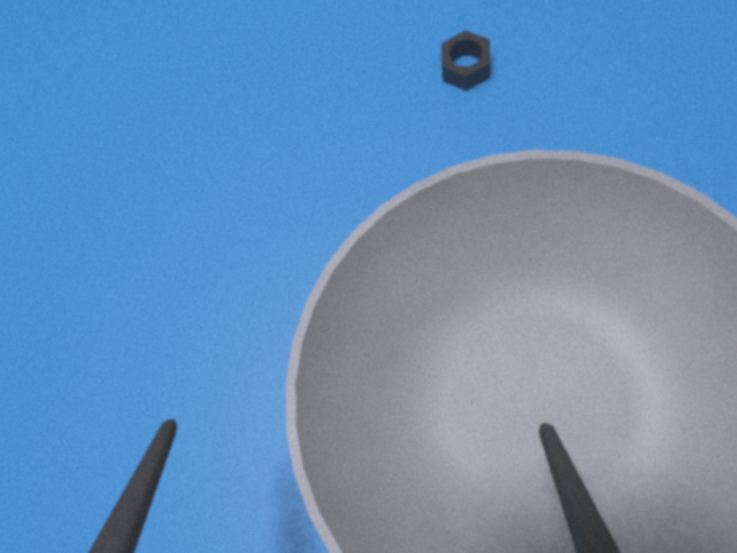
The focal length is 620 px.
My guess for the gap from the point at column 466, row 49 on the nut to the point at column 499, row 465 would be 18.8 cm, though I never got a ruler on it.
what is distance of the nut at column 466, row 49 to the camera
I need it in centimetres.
25.8 centimeters.
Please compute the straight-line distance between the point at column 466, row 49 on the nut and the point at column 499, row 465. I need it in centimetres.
16.5 centimeters.
